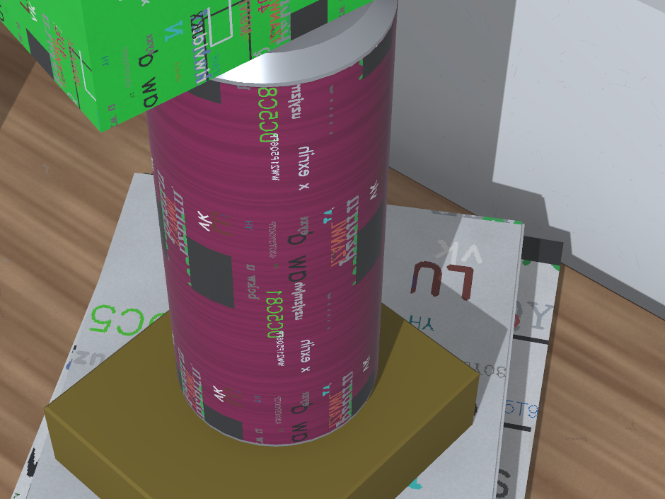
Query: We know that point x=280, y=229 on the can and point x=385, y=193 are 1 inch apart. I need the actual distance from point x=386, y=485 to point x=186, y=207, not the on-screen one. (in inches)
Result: 3.4
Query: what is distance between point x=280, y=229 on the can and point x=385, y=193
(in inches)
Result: 1
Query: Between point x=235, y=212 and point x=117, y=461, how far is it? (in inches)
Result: 3
